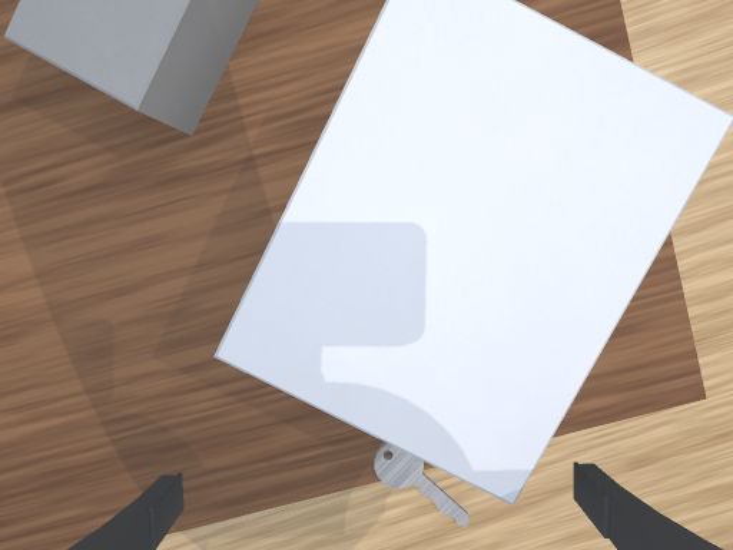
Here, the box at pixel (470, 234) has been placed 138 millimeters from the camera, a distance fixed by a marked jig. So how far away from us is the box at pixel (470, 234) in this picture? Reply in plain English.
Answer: No need to estimate: it's 138 millimeters.
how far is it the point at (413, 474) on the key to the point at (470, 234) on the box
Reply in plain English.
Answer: I get 159 millimeters.
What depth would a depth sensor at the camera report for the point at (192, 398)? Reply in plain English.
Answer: That's 256 millimeters.
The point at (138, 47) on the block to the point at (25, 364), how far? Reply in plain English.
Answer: I get 170 millimeters.
